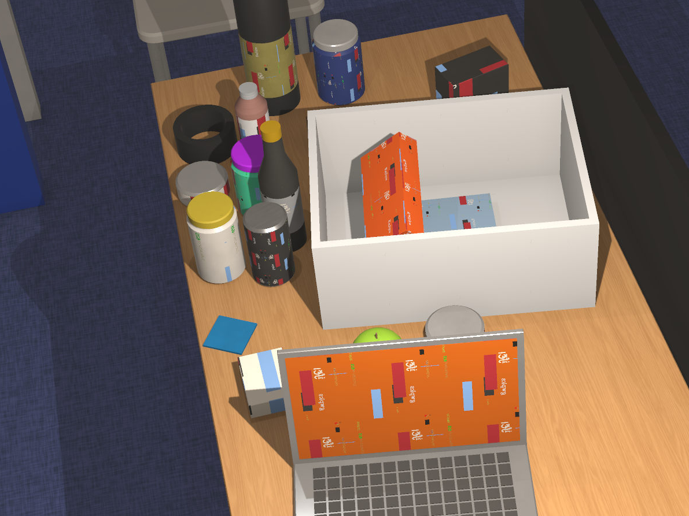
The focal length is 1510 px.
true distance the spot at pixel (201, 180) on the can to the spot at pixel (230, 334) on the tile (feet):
1
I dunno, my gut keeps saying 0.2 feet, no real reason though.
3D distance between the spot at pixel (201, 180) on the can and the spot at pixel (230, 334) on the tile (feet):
1
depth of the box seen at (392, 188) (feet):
7.1
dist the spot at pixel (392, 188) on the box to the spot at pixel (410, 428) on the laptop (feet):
1.2
